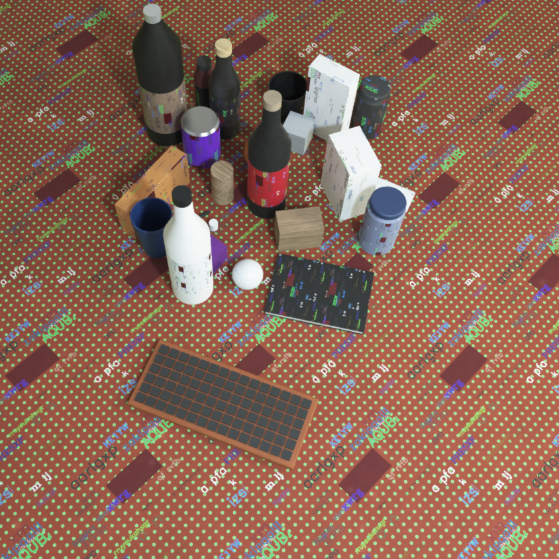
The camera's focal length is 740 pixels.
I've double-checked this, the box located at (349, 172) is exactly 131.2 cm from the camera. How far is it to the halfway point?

65.6 cm

